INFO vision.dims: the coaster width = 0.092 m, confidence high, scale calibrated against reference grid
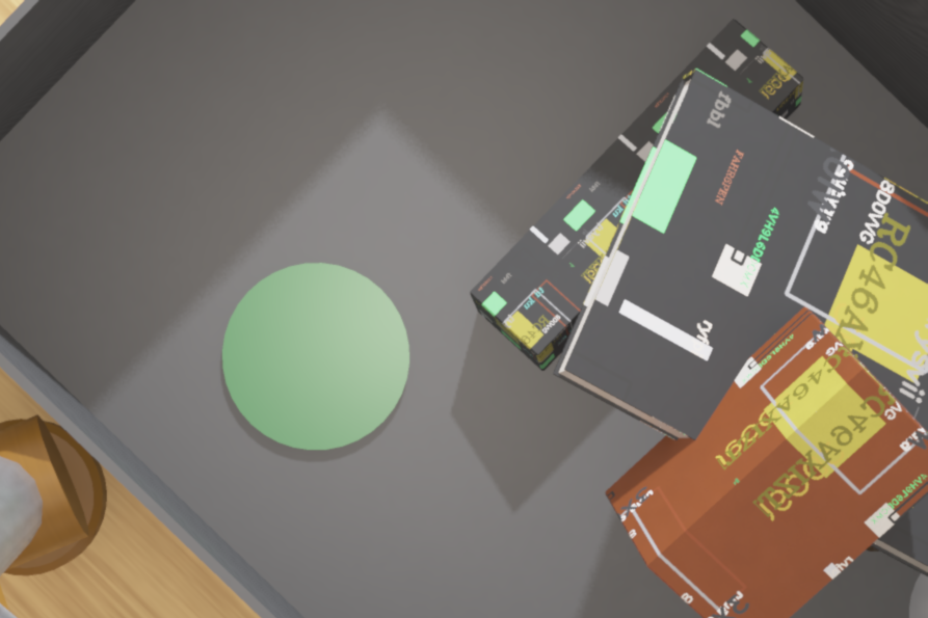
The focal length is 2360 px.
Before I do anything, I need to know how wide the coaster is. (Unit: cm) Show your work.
Real size = 9.2 cm, as given
No estimate is needed, so the answer is 9.2 cm.
